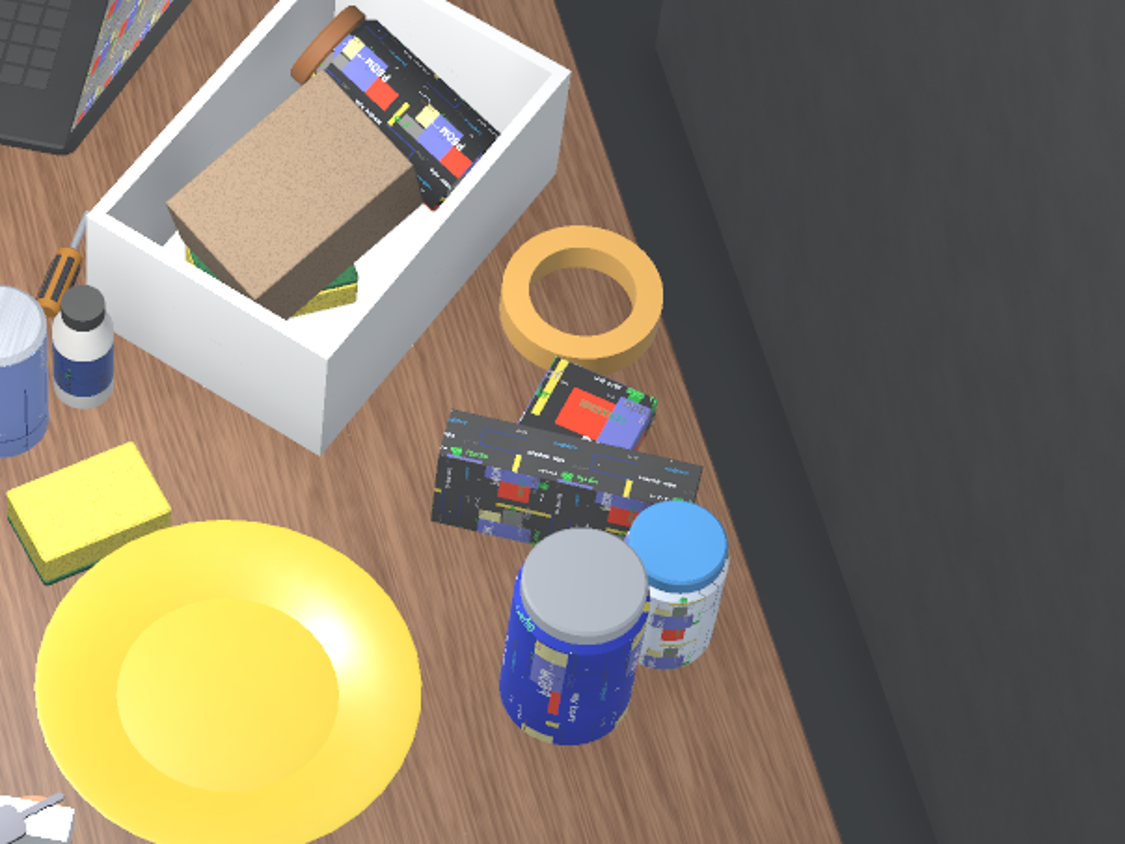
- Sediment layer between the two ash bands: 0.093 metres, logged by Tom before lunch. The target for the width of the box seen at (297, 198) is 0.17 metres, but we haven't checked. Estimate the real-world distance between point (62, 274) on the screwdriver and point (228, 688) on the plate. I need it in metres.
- Looks like 0.34 metres.
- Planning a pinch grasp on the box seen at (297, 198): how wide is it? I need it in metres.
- I'd estimate 0.15 metres.
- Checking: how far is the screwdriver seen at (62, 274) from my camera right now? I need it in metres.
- It's 3.02 metres away.
